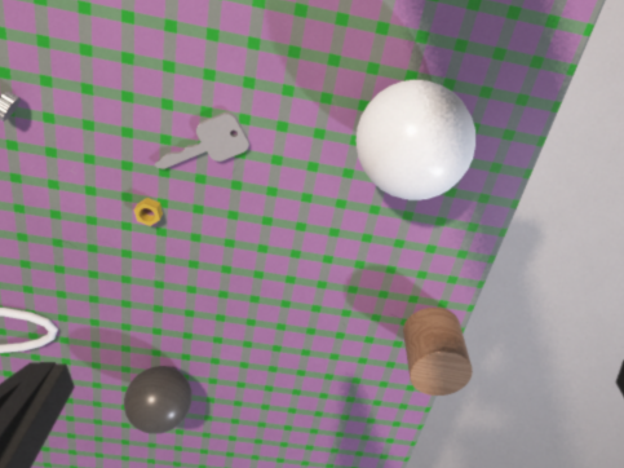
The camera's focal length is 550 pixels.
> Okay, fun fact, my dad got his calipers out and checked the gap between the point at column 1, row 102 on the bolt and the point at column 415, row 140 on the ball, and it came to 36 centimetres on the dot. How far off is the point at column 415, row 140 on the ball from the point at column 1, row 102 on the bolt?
36 centimetres.
